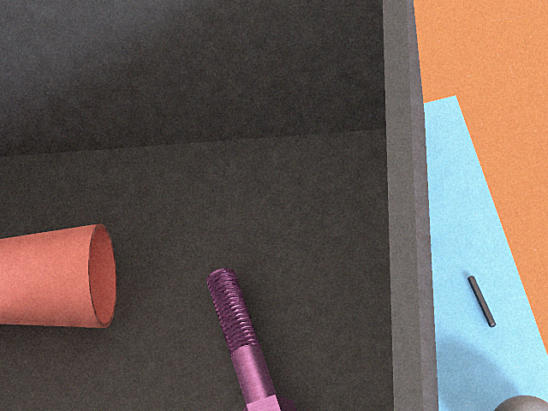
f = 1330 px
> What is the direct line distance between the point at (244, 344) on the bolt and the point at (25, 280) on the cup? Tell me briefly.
14 cm
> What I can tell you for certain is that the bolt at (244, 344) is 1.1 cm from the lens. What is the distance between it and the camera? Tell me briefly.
Roughly 81 cm. The 1.1 cm figure must have the wrong number or unit.
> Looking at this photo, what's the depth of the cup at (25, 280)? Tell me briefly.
That's 82 cm.
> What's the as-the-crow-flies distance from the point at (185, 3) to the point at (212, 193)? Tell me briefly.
That's roughly 15 cm.
